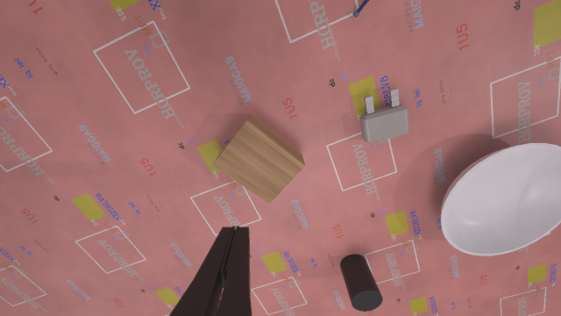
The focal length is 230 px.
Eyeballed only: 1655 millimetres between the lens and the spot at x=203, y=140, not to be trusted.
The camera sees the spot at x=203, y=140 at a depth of 222 millimetres.
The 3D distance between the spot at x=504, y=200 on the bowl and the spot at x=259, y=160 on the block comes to 270 millimetres.
